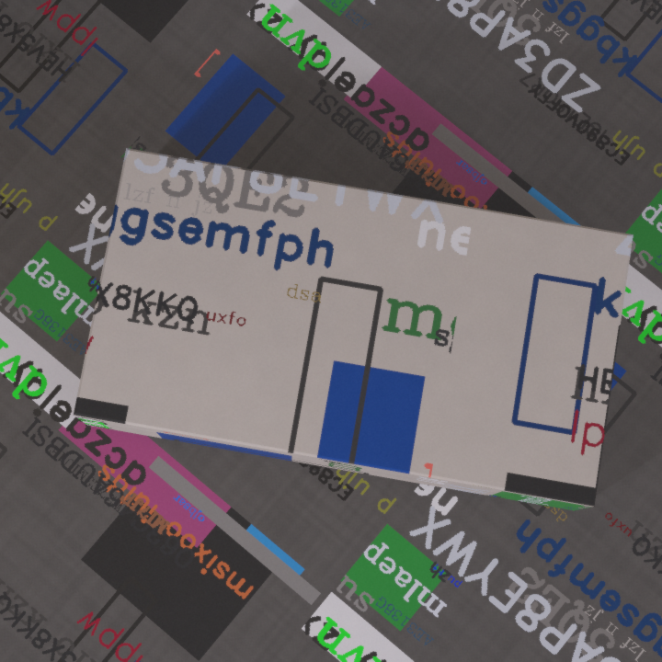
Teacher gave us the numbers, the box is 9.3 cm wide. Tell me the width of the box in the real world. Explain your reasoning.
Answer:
Real size ≈ 9.3 cm (your figure)
So the width is 9.3 cm.
